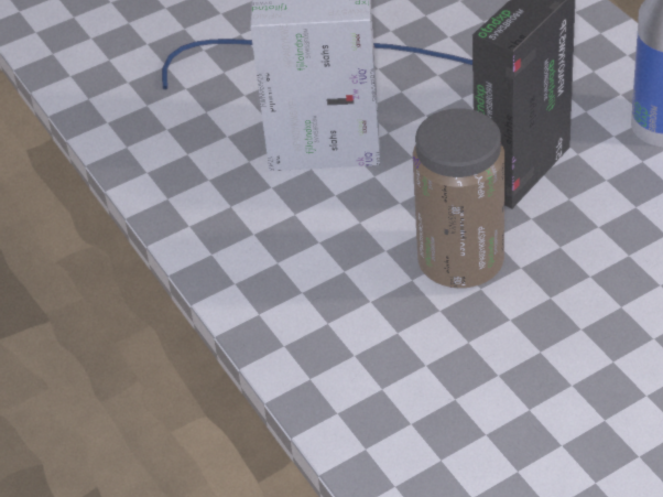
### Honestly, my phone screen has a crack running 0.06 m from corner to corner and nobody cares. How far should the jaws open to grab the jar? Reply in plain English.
Maybe 0.07 m.

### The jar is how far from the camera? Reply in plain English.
Roughly 1.22 m.

